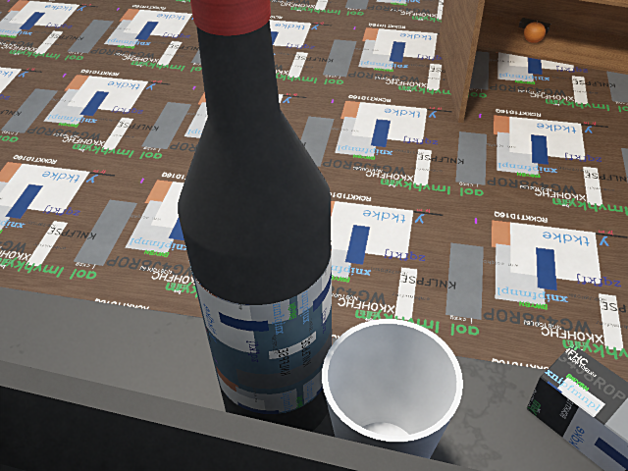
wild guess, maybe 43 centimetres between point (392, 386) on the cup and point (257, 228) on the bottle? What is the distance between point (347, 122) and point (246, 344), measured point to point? about 144.4 centimetres
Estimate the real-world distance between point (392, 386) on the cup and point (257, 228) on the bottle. about 17.1 centimetres
